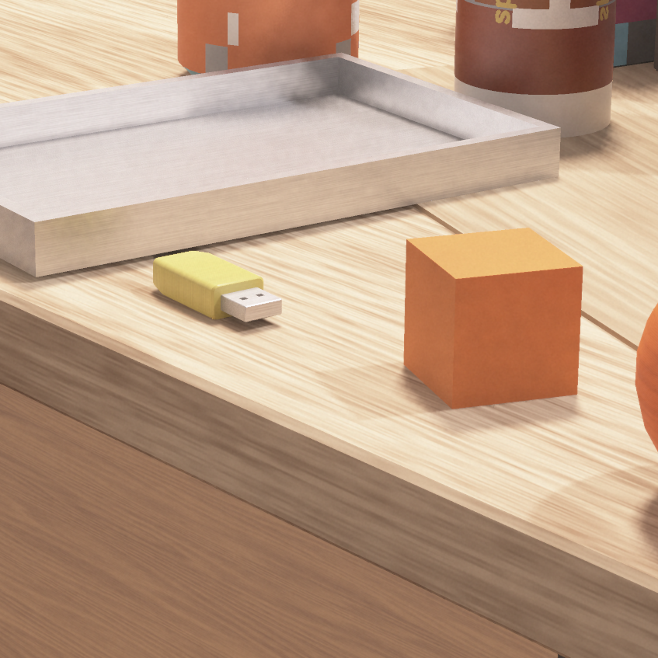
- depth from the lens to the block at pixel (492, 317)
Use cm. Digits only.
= 65
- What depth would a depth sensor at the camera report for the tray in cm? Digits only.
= 86
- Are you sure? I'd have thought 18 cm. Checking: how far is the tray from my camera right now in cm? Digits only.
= 86
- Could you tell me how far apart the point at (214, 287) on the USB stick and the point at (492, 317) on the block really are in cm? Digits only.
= 9
